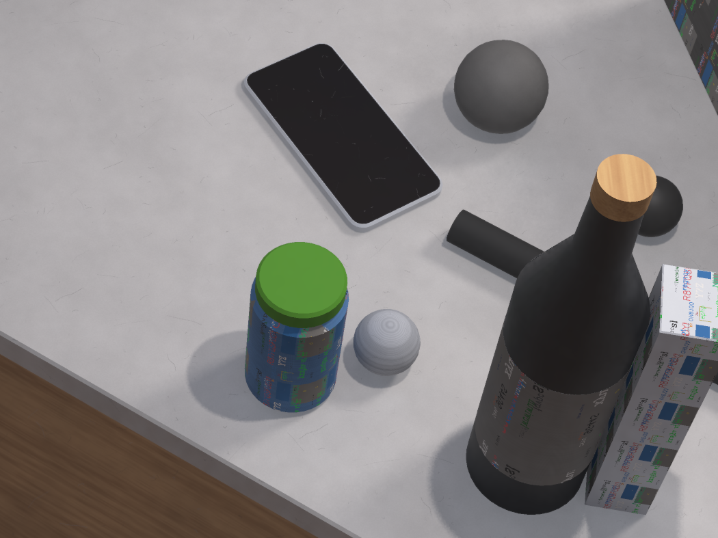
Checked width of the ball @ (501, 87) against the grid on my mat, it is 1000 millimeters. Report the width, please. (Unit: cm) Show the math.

1000 millimeters can't be right, so I'll go by the picture.
Distance ≈ 126.5 cm
Edge pixels: (454, 86), (548, 86)
Span in the image = 548 - 454 = 94 px
Focal length ≈ 1800 px
Real span = distance · span in the image / focal length = 126.5 · 94 / 1800 = 6.6 cm
